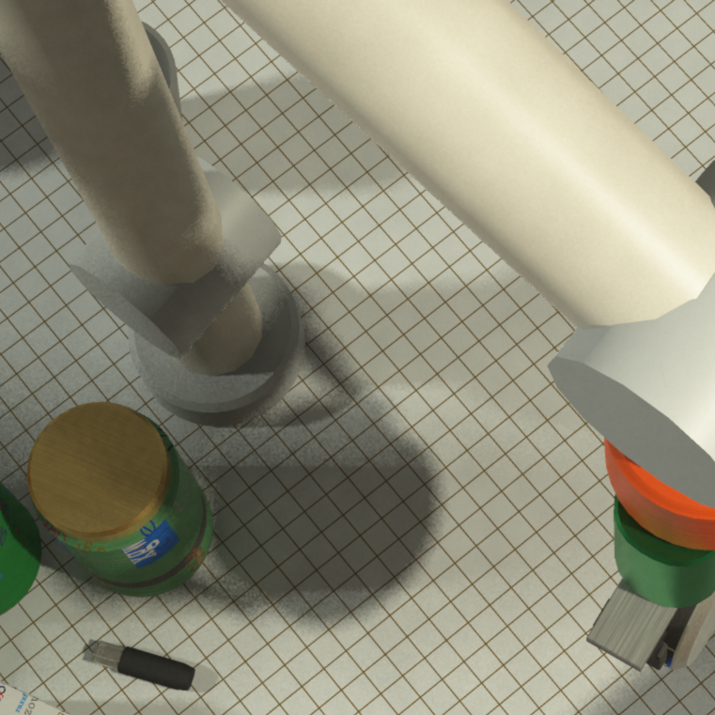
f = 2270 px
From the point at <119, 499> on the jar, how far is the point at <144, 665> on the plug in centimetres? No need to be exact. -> About 14 cm
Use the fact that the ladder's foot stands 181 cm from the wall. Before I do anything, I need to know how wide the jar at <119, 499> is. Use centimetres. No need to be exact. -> About 7 cm
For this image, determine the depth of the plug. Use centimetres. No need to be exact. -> About 119 cm
